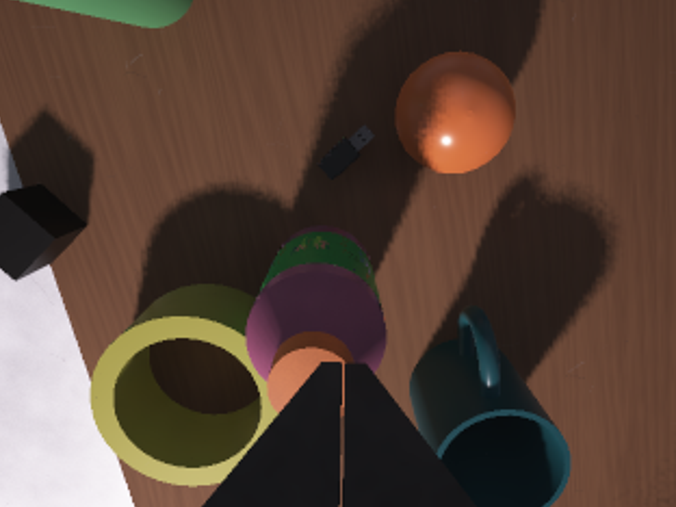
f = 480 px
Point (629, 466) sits 31.8 cm from the camera.
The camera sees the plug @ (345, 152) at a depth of 24.9 cm.
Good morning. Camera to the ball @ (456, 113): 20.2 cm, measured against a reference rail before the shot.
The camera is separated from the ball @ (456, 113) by 20.2 cm.
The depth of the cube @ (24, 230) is 24 cm.
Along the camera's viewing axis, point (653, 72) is 25 cm out.
